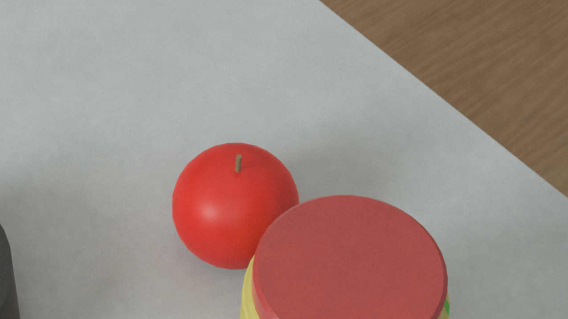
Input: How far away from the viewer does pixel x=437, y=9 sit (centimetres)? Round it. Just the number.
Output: 194
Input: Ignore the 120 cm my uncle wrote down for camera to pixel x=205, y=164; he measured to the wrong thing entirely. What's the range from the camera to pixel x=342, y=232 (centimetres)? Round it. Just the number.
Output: 61
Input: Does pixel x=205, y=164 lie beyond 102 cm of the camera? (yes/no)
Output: No.
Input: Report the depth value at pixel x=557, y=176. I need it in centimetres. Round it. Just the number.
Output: 178
